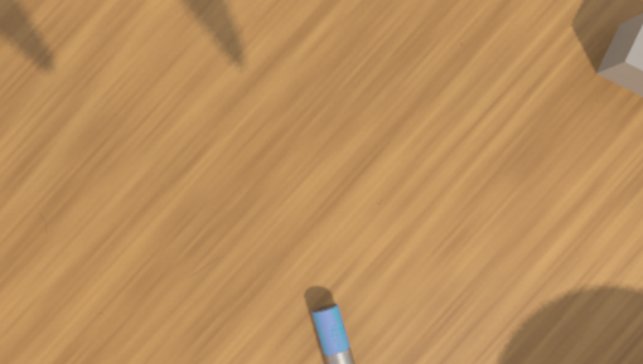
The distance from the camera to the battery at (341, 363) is 25cm.
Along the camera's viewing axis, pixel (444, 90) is 26cm out.
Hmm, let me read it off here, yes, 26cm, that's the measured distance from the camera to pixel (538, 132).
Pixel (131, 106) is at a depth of 26cm.
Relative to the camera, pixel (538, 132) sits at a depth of 26cm.
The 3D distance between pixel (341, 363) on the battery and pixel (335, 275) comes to 3cm.
